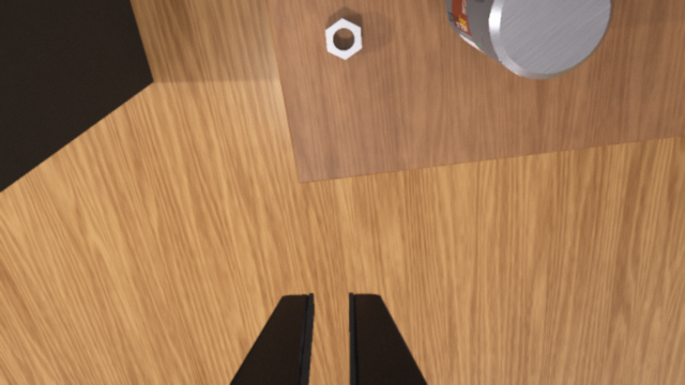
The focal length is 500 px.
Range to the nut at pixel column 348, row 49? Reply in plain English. Approximately 37.4cm.
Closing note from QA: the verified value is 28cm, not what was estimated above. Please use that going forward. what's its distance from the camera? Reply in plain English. Using the given value, 28cm.
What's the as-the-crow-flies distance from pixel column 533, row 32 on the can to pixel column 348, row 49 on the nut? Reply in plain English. It comes to 11cm.
